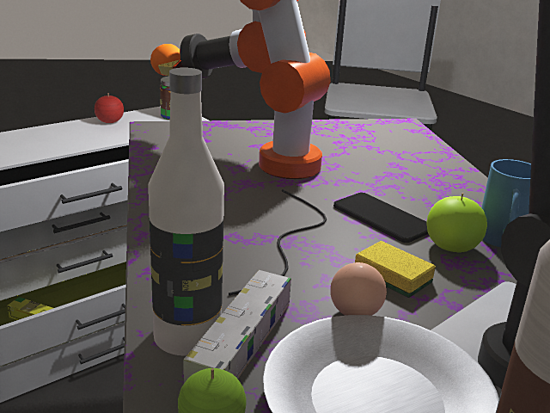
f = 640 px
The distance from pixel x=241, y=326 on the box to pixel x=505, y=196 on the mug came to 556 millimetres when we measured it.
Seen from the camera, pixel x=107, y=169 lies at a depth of 1900 millimetres.
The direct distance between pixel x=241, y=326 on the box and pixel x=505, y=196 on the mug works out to 556 millimetres.
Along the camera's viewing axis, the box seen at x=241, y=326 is 820 millimetres out.
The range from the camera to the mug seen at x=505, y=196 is 1109 millimetres.
